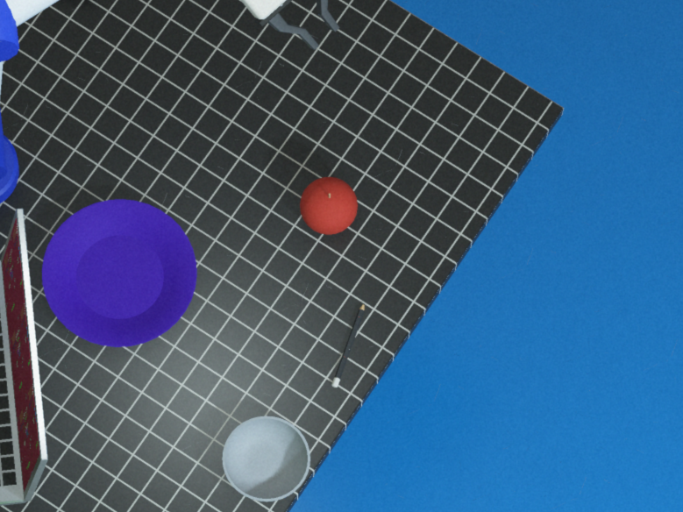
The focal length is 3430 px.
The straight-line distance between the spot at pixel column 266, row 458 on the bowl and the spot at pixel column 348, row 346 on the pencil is 0.6 ft.
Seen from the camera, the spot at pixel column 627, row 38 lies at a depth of 16.5 ft.
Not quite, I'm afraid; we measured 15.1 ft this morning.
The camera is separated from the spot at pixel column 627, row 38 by 15.1 ft.
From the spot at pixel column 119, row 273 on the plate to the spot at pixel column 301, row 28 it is 1.3 ft.
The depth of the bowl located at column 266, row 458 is 12.4 ft.
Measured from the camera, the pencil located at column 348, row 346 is 12.5 ft away.
